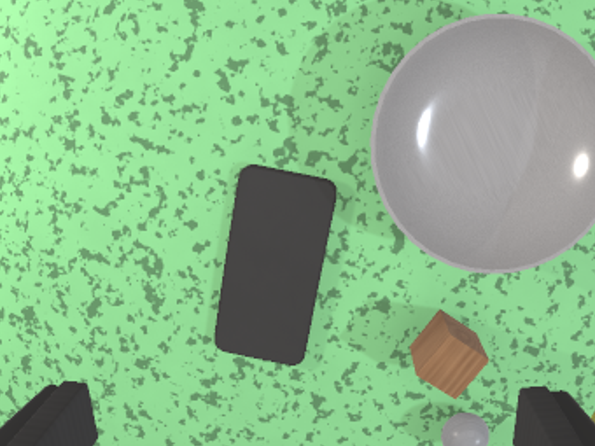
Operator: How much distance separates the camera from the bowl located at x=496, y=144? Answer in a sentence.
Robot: The z-distance from the camera to the bowl located at x=496, y=144 is 0.423 m.
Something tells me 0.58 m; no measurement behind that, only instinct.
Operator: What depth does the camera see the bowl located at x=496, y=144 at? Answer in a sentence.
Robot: In camera coordinates, the bowl located at x=496, y=144 has a depth of 0.423 m.
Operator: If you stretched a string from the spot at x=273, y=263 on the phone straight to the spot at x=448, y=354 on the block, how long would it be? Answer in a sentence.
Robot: The segment joining the spot at x=273, y=263 on the phone and the spot at x=448, y=354 on the block has a length of 0.145 m.
